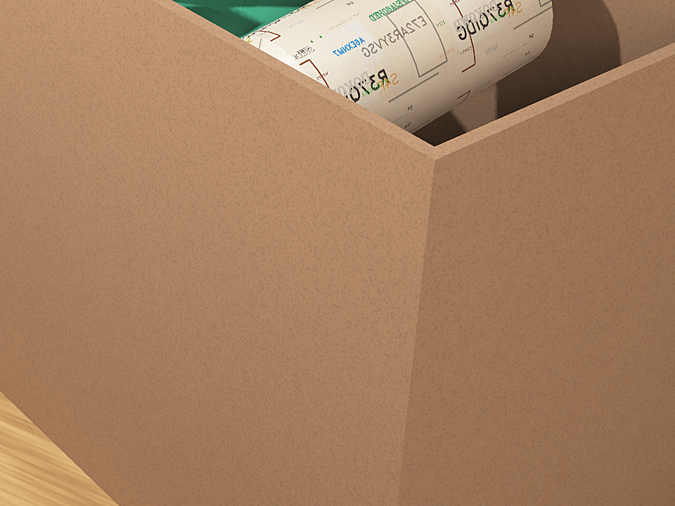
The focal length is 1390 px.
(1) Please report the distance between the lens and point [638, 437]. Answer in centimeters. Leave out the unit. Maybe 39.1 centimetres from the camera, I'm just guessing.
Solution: 48.1
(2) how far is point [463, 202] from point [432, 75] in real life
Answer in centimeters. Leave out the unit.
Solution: 20.1
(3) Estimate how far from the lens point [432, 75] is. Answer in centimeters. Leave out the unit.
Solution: 53.3
